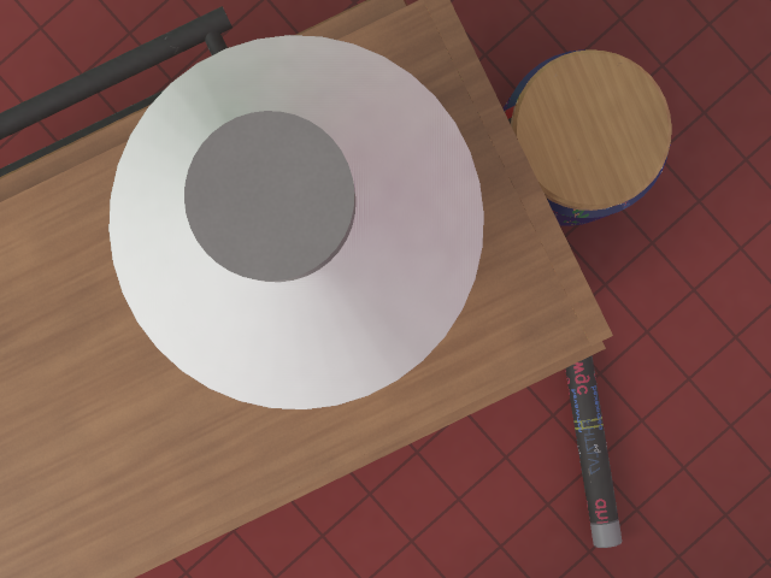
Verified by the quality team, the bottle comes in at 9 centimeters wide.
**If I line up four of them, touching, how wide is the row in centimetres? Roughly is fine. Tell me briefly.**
It works out to 36 centimeters.

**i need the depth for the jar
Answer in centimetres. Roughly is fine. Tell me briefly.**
Depth: 70 centimeters.

